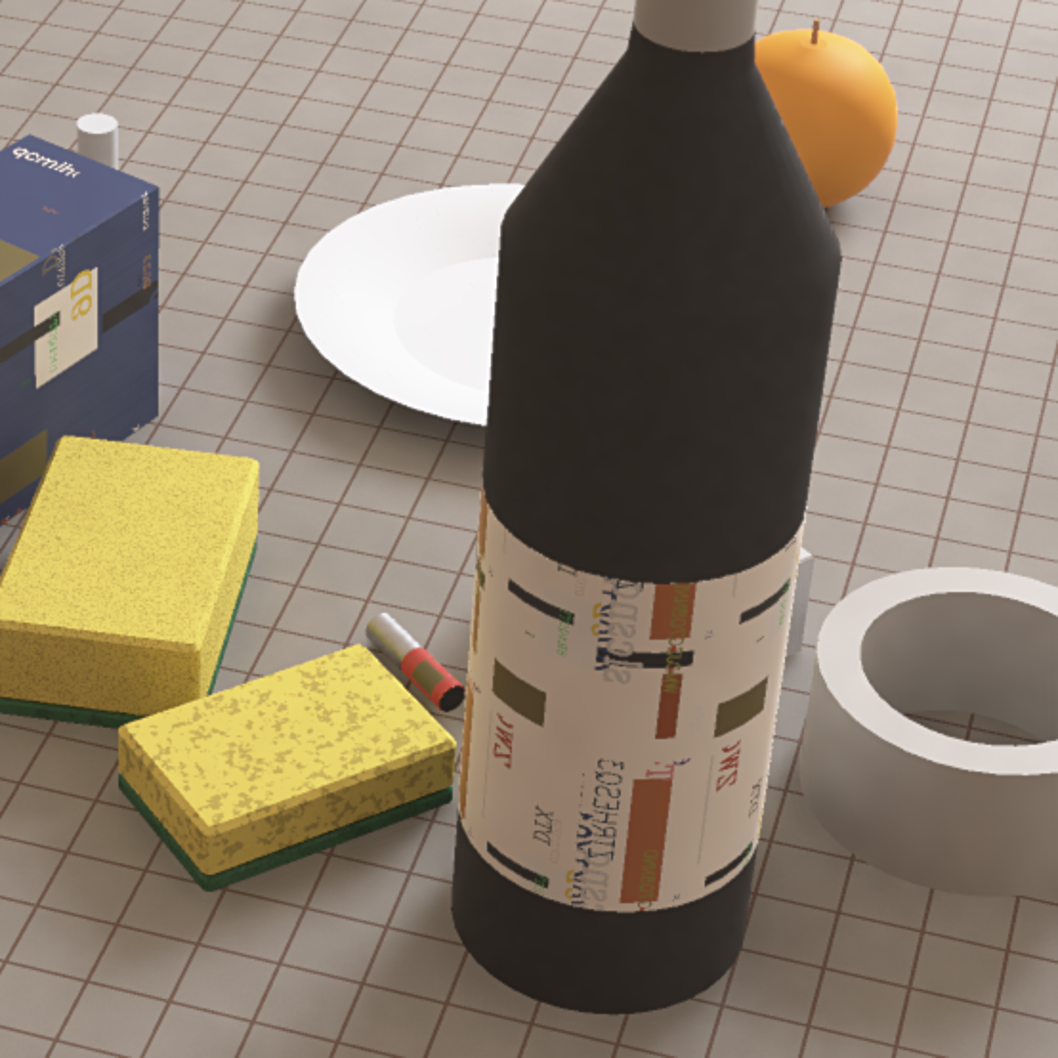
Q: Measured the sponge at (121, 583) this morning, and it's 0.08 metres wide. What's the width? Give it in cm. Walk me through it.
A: Real size = 8.0 cm (as stated)
Answer: 8.0 cm
